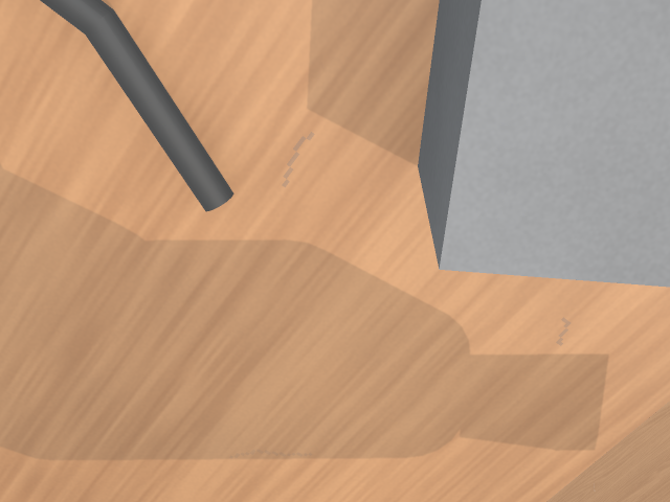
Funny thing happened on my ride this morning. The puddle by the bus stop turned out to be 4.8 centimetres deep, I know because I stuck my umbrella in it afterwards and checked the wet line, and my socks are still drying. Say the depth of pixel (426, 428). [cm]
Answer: 14.1
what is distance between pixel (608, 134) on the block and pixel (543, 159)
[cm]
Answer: 0.7
